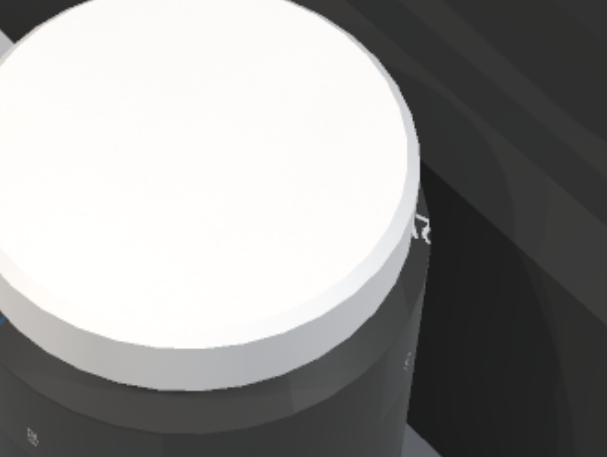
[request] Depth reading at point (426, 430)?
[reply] around 417 mm
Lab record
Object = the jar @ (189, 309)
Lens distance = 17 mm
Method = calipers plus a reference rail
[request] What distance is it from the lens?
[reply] That 17 mm doesn't fit this picture. I'd estimate 316 mm.
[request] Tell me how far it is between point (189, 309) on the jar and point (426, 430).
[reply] around 111 mm
